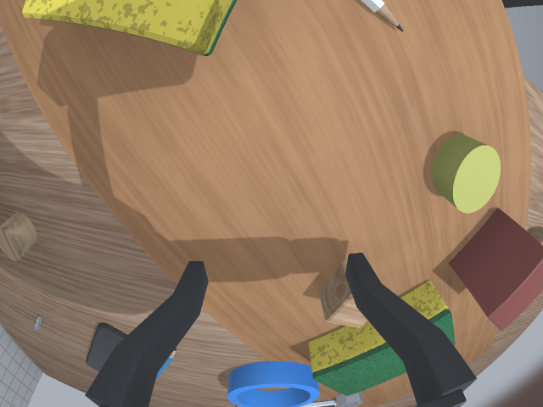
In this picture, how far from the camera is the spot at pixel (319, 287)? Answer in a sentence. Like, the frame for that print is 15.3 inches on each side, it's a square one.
I'd say 6.2 inches.
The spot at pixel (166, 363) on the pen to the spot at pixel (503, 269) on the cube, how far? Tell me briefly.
Just about 11.4 inches.
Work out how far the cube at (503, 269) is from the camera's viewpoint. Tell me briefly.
Close to 4.4 inches.
